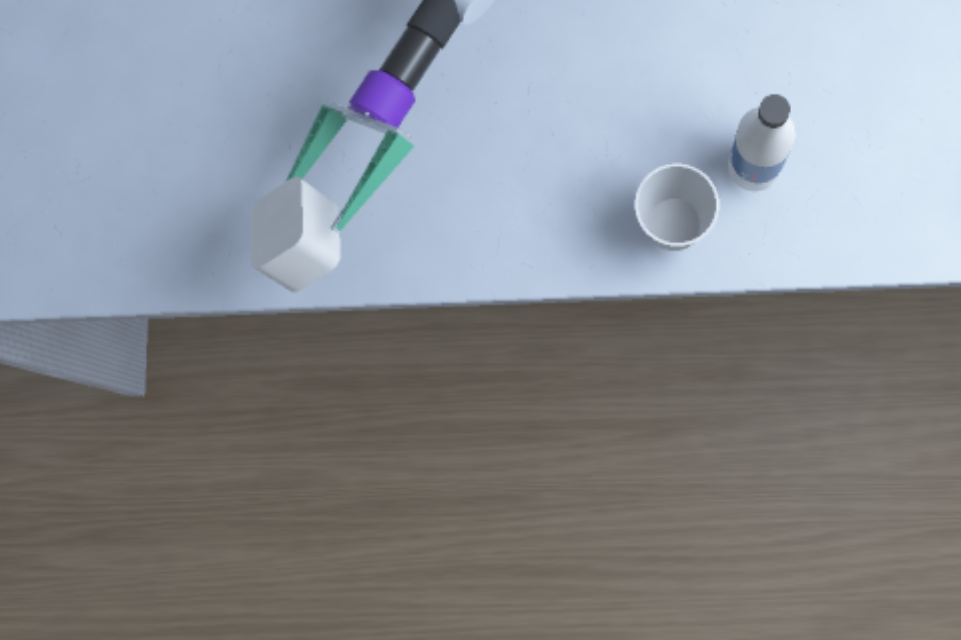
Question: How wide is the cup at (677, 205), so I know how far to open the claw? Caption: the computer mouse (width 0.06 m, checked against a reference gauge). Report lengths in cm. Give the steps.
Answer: Distance from the camera ≈ 157.1 cm
Endpoints: (636, 207), (717, 207)
Size in the image = 717 - 636 = 81 px
Focal length ≈ 1460 px
Real size = distance from the camera · size in the image / focal length = 157.1 · 81 / 1460 = 8.7 cm
